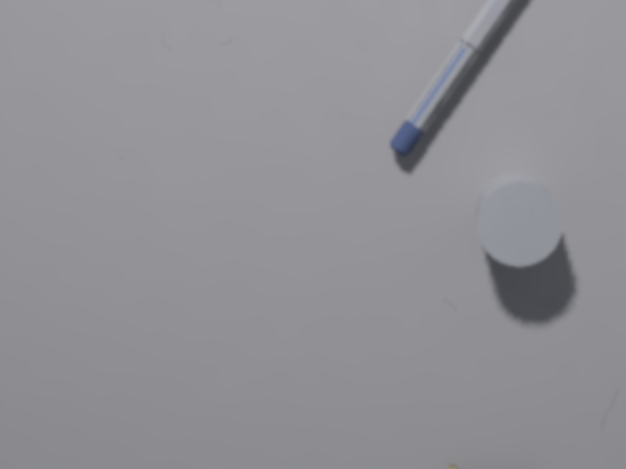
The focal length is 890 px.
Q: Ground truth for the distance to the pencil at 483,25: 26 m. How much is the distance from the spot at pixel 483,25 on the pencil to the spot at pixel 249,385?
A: 13.6 cm
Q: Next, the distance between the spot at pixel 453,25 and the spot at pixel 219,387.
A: 13.7 cm
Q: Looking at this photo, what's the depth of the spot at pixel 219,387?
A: 30 cm
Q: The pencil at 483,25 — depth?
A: Roughly 25.9 cm. The 26 m figure must have the wrong number or unit.
